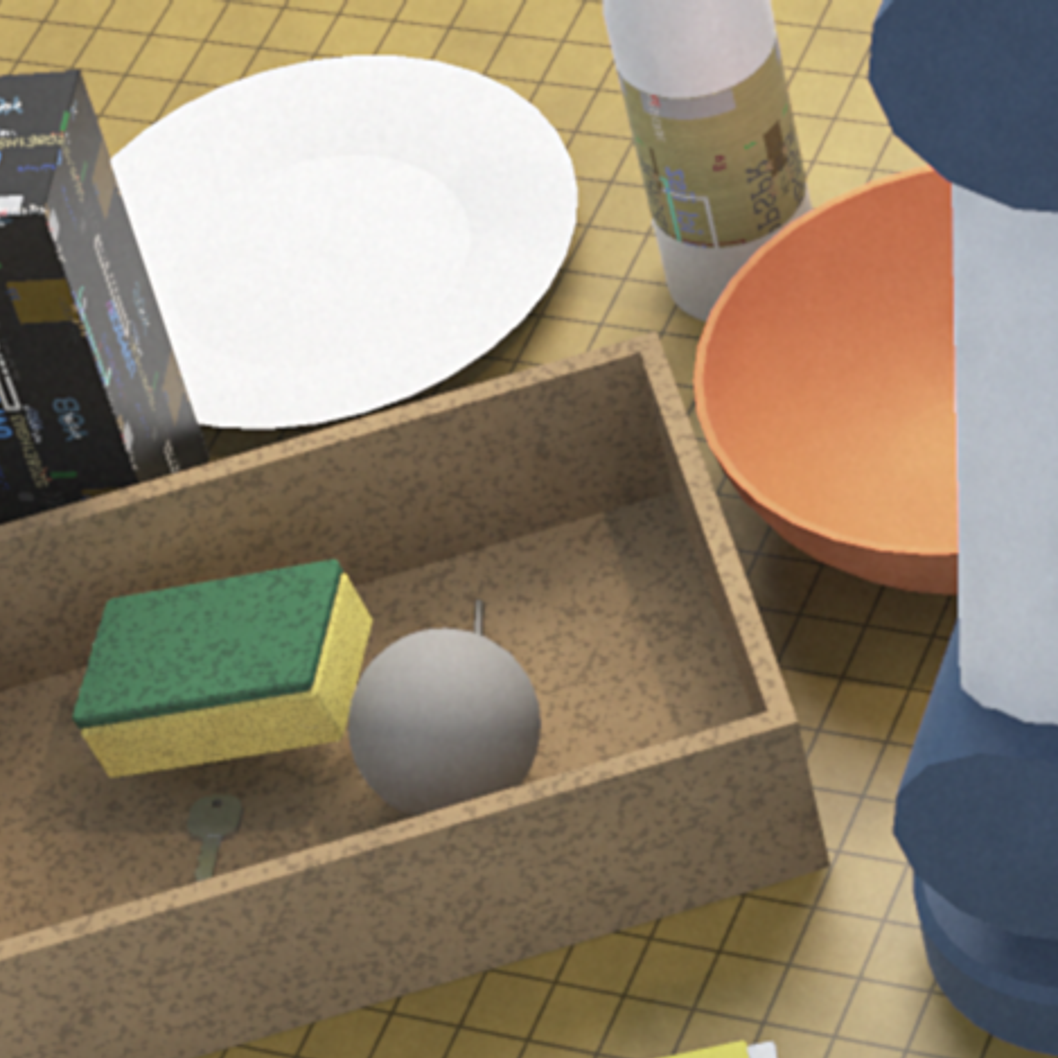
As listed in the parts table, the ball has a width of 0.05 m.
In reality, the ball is 0.05 m wide.
